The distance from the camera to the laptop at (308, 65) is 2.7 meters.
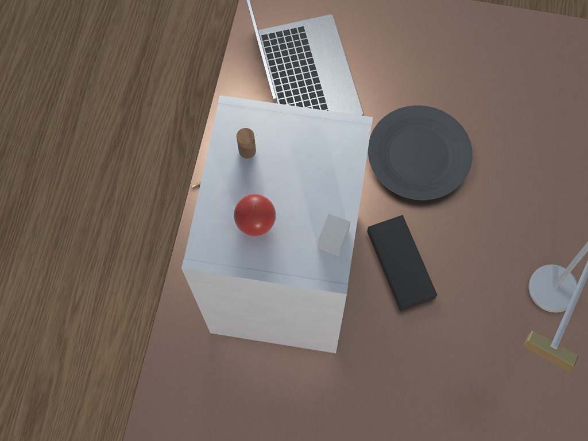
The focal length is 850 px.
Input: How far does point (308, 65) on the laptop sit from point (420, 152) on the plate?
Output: 0.46 meters
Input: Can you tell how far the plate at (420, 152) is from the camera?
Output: 2.6 meters
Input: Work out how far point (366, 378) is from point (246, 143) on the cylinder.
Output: 0.85 meters
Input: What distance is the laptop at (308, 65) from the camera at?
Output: 2.7 meters
